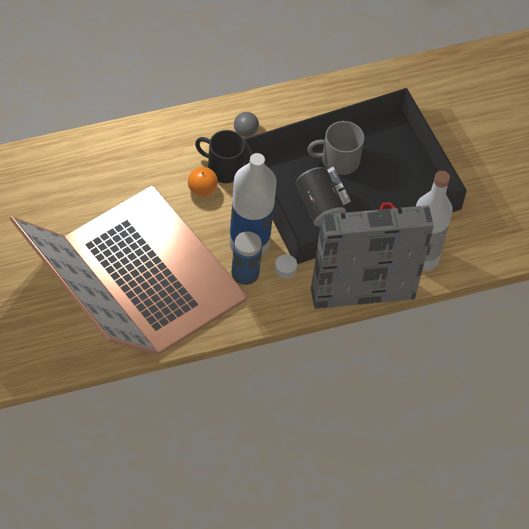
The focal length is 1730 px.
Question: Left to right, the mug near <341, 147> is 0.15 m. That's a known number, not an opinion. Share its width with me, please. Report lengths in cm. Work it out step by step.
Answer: Real size = 15.0 cm (your figure)
There's nothing to calculate: the width is 15.0 cm.
